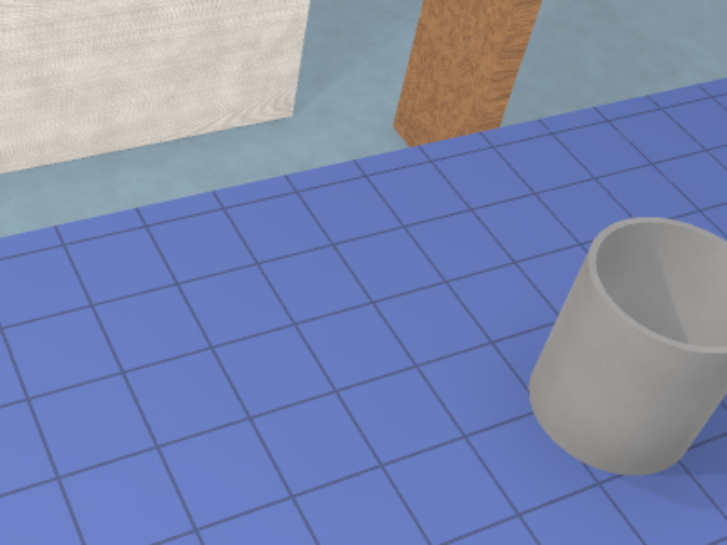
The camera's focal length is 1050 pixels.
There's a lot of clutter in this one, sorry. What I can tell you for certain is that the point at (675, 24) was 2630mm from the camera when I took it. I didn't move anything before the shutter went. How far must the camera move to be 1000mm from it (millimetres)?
1630mm

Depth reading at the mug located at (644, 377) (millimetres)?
394mm

